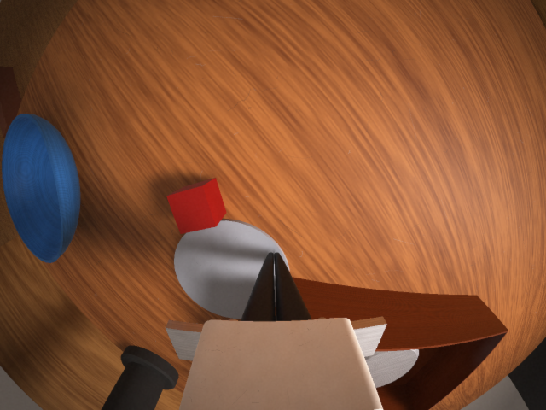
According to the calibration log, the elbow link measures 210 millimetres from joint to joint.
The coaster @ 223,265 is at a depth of 170 millimetres.
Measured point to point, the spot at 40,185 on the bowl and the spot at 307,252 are 297 millimetres apart.
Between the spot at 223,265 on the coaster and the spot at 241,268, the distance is 14 millimetres.
